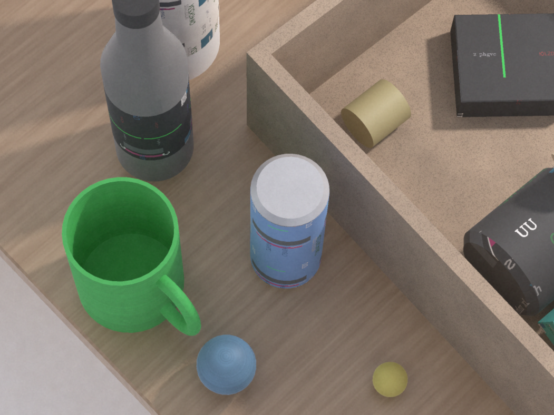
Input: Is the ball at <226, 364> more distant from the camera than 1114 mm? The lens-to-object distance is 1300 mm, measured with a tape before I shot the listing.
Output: yes
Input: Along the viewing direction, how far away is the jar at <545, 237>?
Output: approximately 1300 mm
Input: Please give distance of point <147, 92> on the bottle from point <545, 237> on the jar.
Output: approximately 347 mm
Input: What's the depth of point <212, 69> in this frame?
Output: approximately 1458 mm
